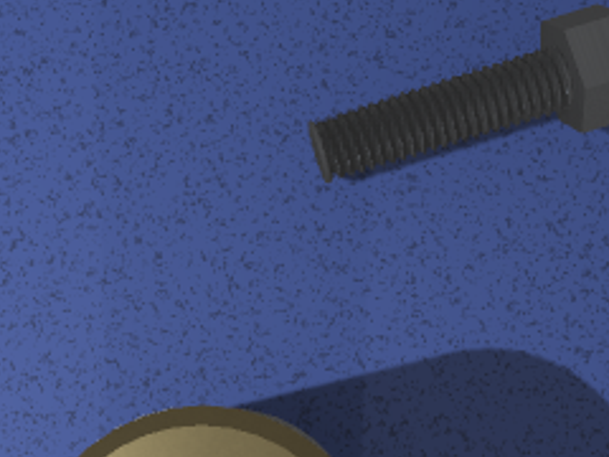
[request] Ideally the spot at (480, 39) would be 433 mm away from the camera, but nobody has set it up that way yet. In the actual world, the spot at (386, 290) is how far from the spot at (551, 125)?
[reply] 72 mm.
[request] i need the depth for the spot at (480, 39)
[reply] 344 mm.
